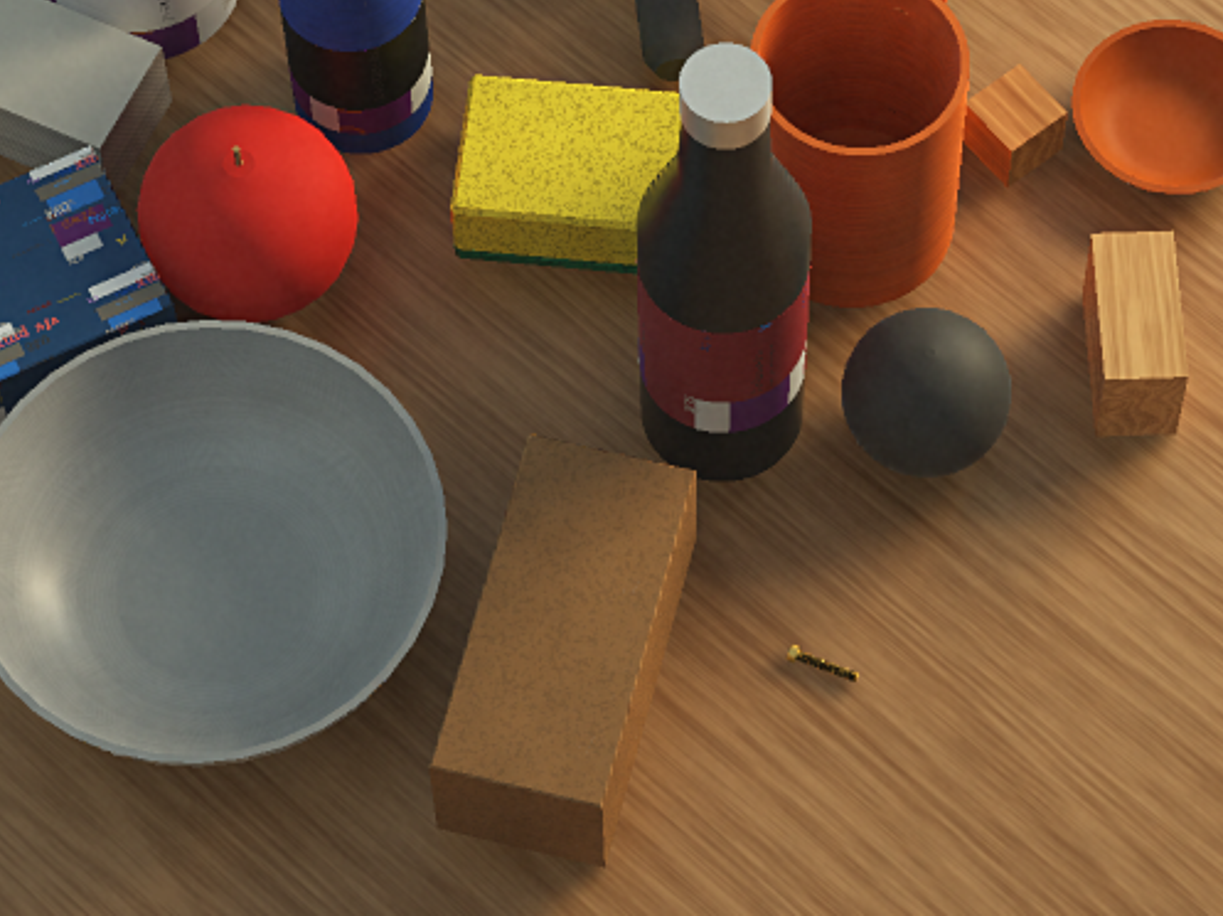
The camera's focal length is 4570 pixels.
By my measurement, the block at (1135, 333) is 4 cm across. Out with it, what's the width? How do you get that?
Actual span = 4.0 cm (from the question)
There's nothing to calculate: the width is 4.0 cm.
